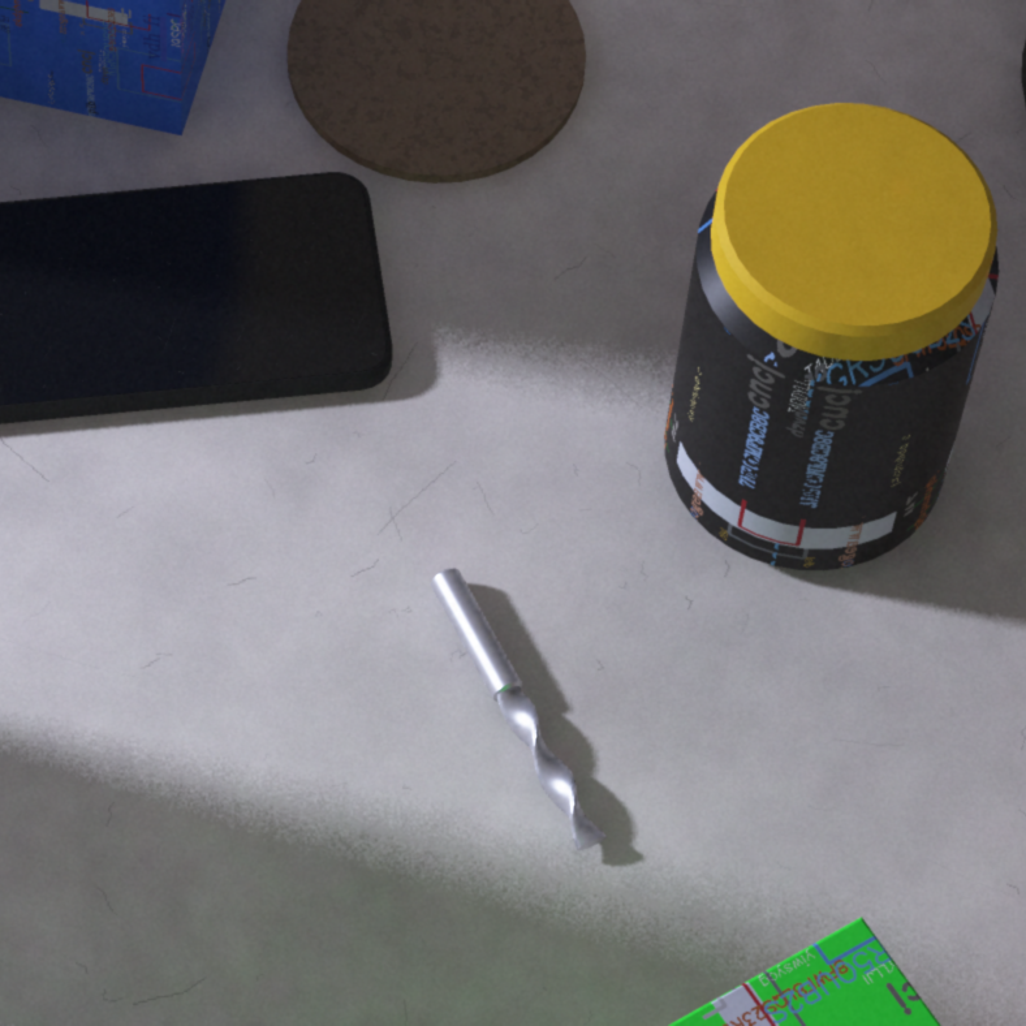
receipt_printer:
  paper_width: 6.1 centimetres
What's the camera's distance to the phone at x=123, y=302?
121.8 centimetres.
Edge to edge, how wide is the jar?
7.4 centimetres.
